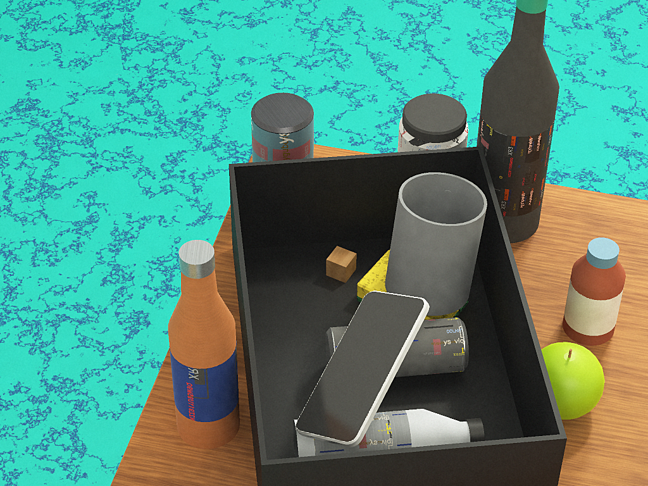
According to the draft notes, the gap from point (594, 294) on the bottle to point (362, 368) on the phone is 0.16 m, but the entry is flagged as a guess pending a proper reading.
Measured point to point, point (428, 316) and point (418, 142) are 0.19 m apart.
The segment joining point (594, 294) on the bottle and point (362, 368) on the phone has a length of 0.26 m.
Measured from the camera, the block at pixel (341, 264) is 1.57 m away.
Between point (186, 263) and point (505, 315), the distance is 0.36 m.
